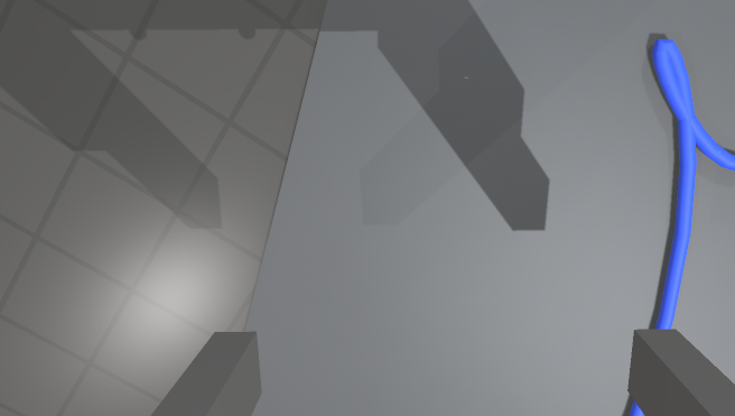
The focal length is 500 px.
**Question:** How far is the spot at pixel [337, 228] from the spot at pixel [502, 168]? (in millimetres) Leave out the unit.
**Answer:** 67

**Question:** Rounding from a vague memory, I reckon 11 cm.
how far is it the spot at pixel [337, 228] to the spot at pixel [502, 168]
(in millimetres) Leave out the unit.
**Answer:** 67

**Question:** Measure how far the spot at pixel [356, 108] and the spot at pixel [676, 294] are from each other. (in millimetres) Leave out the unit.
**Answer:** 144

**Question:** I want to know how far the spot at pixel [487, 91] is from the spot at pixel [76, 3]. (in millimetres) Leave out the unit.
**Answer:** 147

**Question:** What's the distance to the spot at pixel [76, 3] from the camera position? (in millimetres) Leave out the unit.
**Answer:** 181

